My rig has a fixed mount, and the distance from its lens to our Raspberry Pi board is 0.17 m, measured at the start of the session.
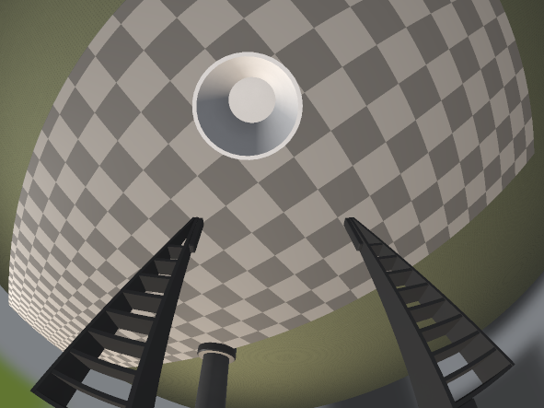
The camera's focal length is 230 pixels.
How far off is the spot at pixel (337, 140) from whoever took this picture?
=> I'd say 0.238 m.
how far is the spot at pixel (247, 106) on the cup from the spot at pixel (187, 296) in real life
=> Looks like 0.314 m.
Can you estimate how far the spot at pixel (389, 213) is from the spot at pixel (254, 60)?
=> Just about 0.253 m.
